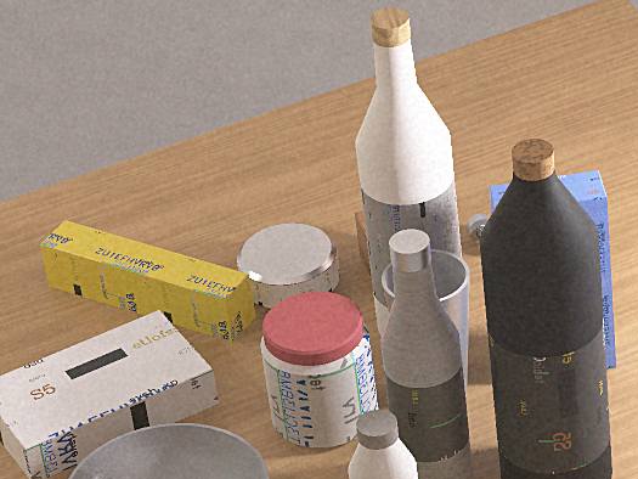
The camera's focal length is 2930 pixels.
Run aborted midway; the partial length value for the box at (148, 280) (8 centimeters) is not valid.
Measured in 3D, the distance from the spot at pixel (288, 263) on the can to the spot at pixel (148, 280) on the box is 12 centimeters.
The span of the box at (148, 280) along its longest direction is 20 centimeters.
